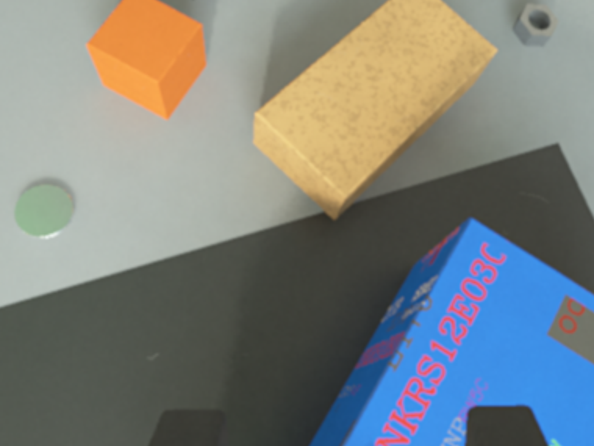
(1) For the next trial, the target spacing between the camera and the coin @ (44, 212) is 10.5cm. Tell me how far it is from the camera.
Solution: 26.8cm
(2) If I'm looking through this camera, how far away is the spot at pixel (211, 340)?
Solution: 26cm
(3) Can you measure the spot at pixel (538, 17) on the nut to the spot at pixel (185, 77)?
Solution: 19.2cm
